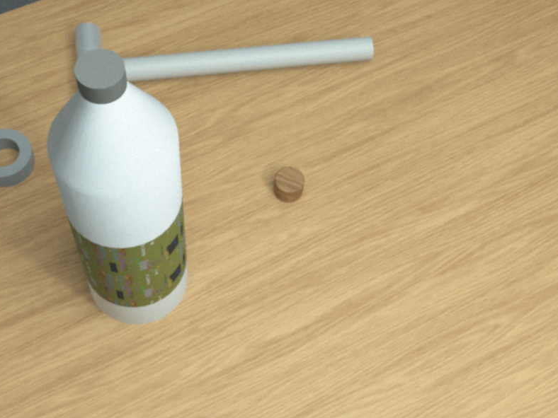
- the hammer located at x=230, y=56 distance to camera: 0.894m
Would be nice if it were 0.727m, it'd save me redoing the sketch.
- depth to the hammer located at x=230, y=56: 0.894m
